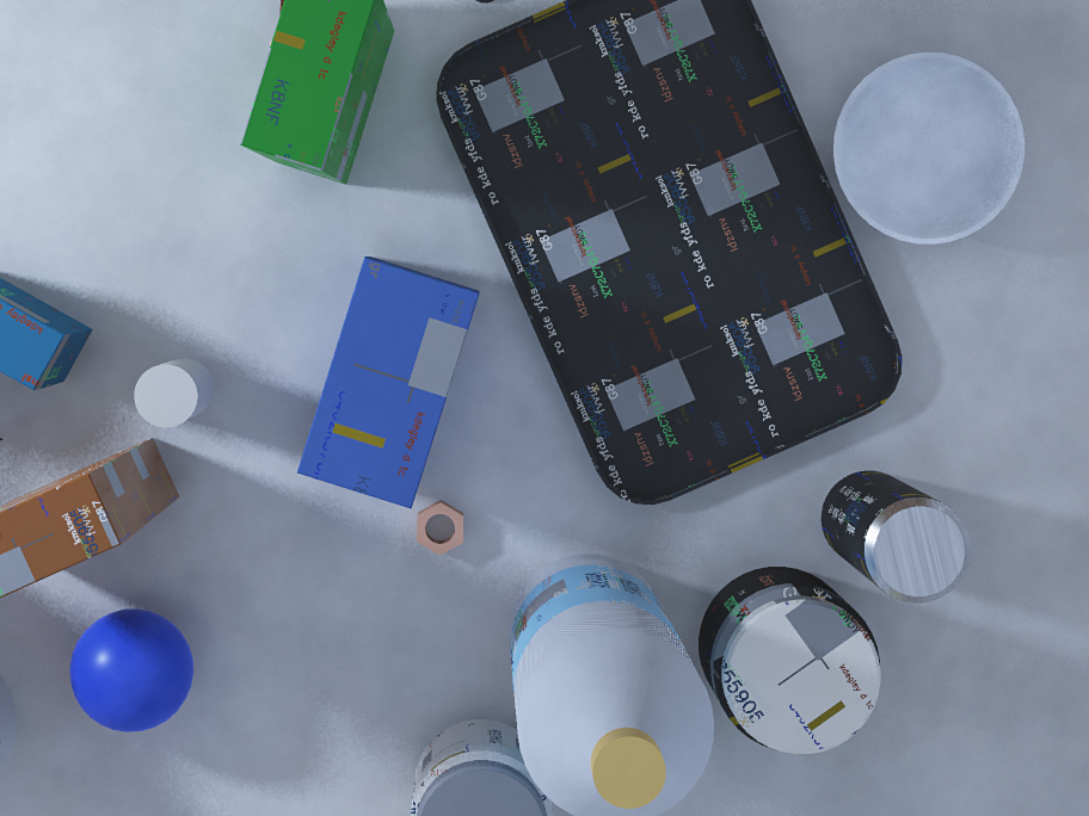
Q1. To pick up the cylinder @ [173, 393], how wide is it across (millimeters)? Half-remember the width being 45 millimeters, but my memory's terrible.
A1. I'd put it at 32 millimeters.

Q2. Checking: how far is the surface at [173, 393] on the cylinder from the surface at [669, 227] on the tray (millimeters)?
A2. About 288 millimeters apart.

